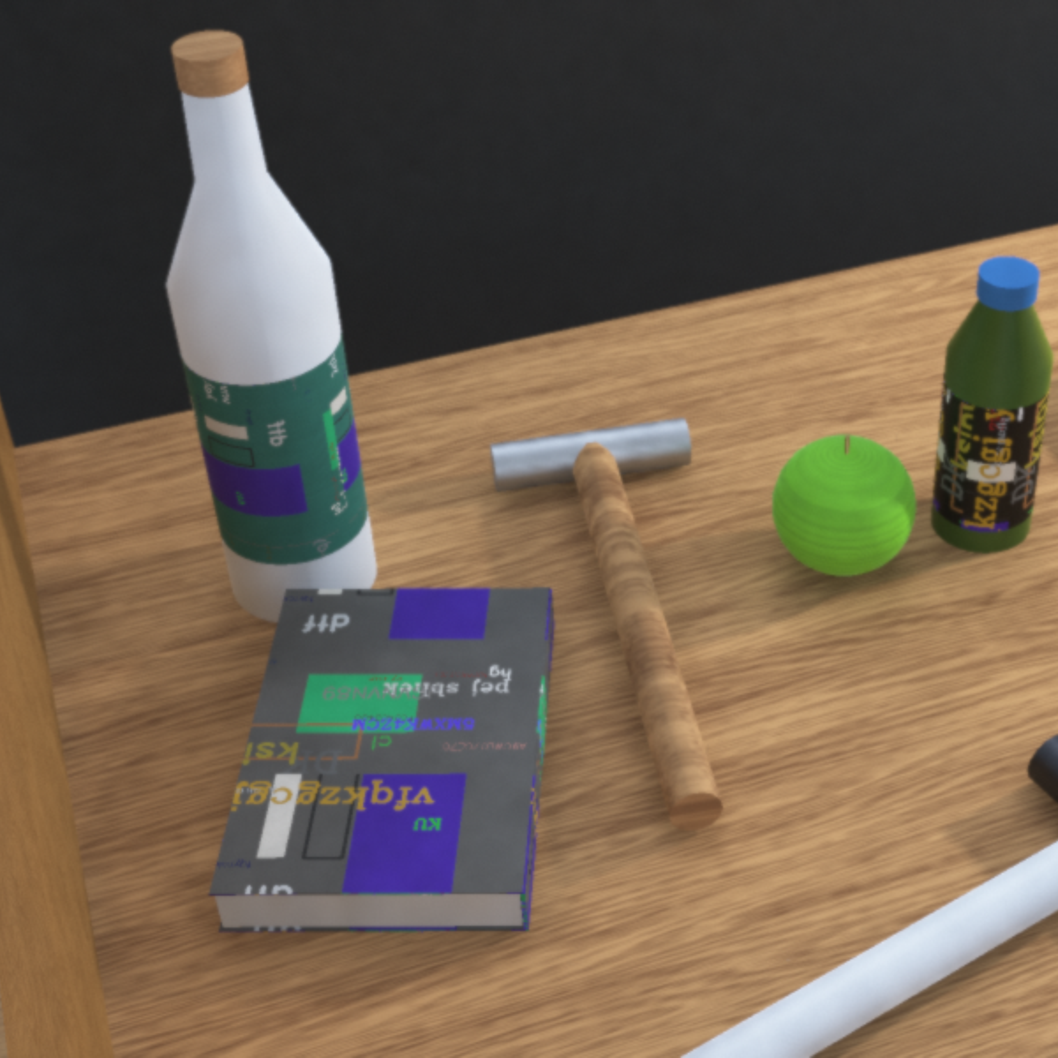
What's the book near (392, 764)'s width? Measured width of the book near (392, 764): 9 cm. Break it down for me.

Physical size ~ 9.0 cm (your figure)
Answer: 9.0 cm
